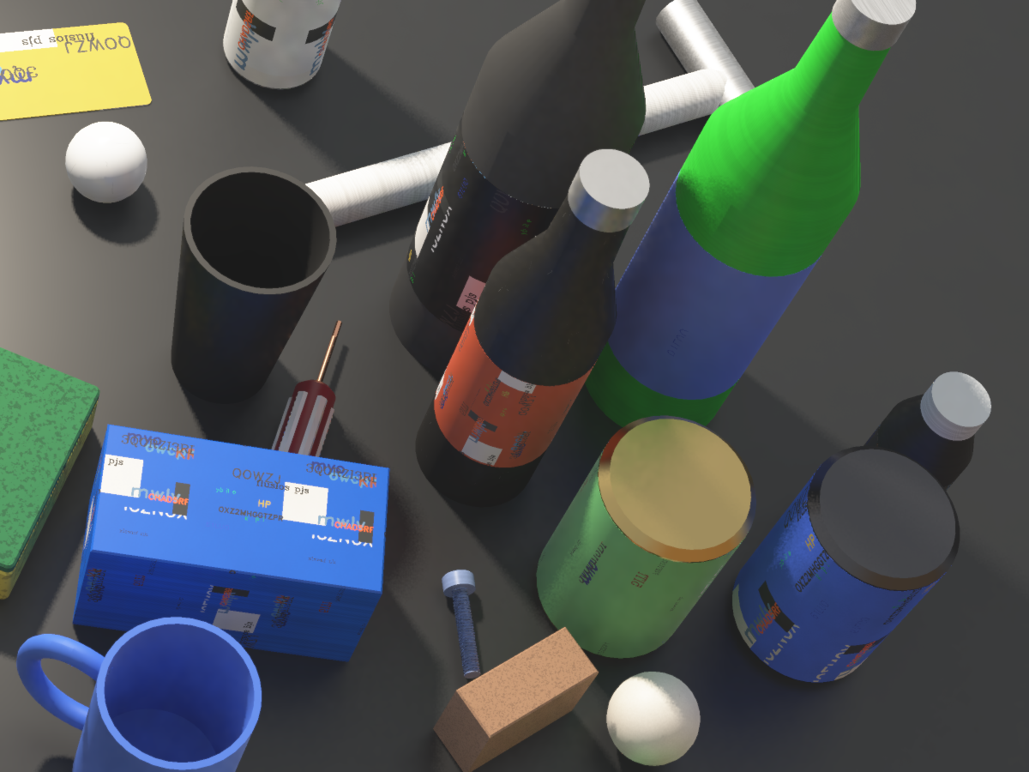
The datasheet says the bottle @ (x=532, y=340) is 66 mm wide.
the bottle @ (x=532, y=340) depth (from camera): 1140 mm.
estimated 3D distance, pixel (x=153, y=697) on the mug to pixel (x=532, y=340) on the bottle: 255 mm.
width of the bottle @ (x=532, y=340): 66 mm.
